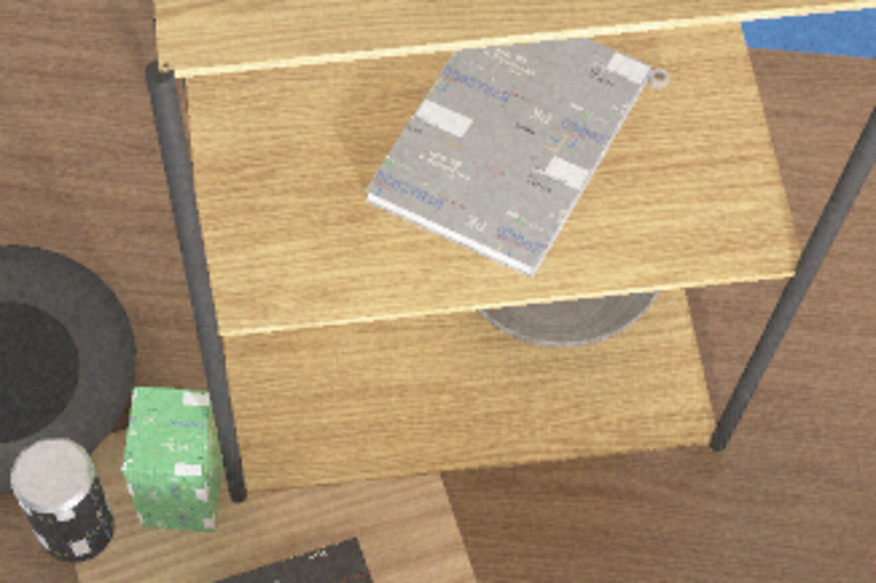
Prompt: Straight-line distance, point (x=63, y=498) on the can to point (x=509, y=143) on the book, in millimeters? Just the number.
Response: 438

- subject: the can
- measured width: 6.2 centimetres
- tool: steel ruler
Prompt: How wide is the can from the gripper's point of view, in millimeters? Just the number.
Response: 62

